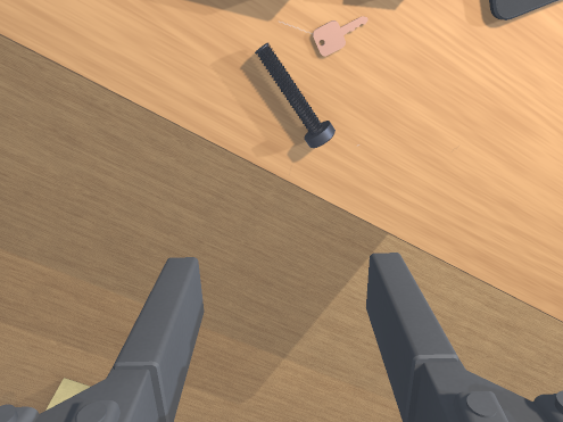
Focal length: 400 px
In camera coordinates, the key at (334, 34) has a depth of 11 inches.
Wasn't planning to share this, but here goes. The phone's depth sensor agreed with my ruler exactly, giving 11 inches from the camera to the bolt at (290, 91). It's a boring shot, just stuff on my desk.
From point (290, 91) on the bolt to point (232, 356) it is 59 inches.
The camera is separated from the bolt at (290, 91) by 11 inches.
